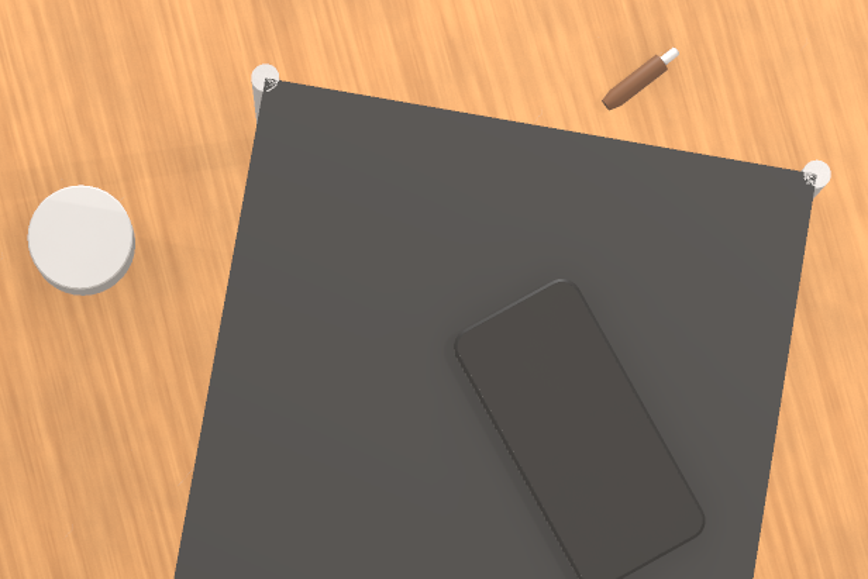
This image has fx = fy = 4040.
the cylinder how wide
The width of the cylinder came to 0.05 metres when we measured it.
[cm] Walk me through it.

Actual size ≈ 5.0 cm (given)
No estimate is needed, so the answer is 5.0 cm.
